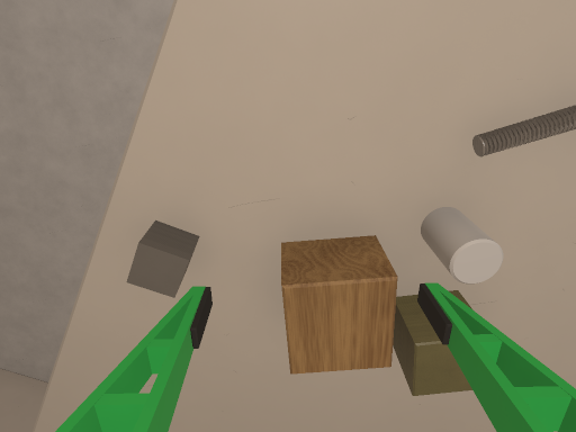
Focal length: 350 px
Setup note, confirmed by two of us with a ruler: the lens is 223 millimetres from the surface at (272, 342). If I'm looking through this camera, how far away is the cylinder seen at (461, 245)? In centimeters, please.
15.3 centimetres
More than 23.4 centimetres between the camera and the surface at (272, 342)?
no
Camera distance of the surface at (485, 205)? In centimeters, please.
18.6 centimetres
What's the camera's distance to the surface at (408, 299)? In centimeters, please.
20.5 centimetres
